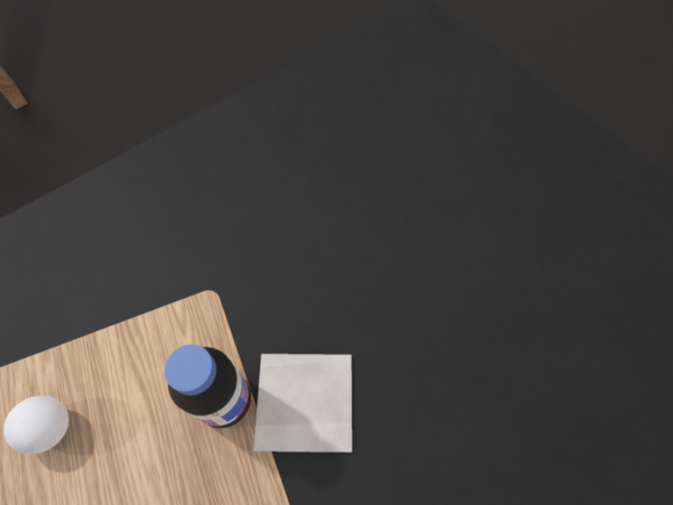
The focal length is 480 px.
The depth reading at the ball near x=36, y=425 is 35 centimeters.
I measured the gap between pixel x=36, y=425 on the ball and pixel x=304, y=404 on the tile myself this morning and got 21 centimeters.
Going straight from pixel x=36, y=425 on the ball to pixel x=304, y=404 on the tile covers 21 centimeters.
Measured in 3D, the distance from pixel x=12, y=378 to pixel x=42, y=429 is 9 centimeters.
